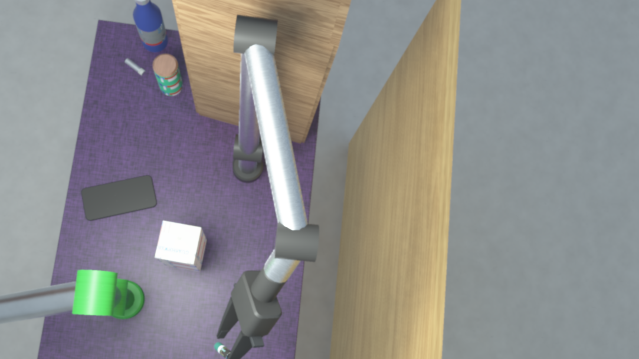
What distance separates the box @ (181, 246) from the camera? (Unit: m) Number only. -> 1.298
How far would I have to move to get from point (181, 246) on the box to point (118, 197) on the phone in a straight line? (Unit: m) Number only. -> 0.287
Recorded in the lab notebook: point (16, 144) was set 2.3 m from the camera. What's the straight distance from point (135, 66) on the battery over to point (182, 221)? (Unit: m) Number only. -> 0.369
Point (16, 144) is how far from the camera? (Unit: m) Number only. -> 2.3
